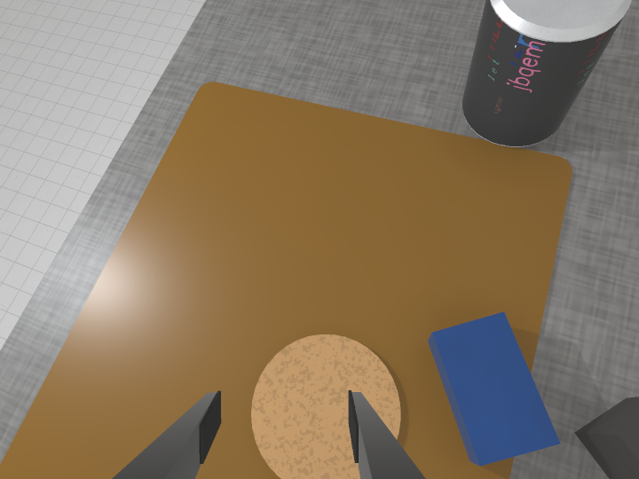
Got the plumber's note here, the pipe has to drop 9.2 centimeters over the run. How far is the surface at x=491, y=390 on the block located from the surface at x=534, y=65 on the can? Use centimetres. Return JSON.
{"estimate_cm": 18.5}

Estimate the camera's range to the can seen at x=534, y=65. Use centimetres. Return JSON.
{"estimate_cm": 26.2}

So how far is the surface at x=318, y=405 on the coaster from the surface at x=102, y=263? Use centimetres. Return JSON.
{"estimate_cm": 19.8}

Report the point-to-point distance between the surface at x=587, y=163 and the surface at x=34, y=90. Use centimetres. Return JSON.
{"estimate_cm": 159.2}

